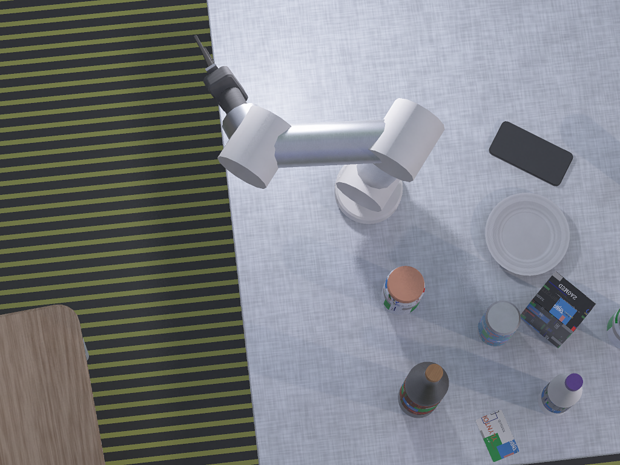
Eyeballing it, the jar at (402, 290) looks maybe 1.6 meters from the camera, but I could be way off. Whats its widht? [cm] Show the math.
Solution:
Distance ≈ 381.7 cm
Opposite edges: (385, 281), (420, 299)
Span in the image = √((420 - 385)² + (299 - 281)²) = 39 px
Focal length ≈ 2070 px
Actual span = distance × span in the image / focal length = 381.7 × 39 / 2070 = 7.2 cm
